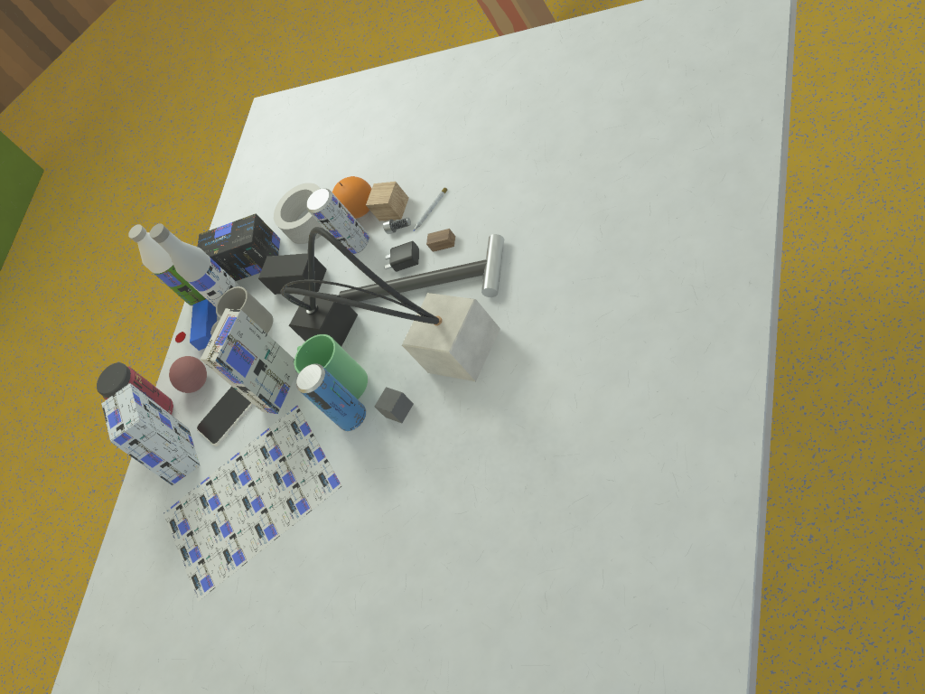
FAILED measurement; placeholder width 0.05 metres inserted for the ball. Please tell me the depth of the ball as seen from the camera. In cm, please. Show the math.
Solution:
True span ≈ 6.4 cm
Opposite edges: (169, 374), (206, 374)
Span in the image = 206 - 169 = 37 px
Focal length ≈ 1270 px
Depth = focal length * true span / span in the image = 1270 * 6.4 / 37 = 219.7 cm
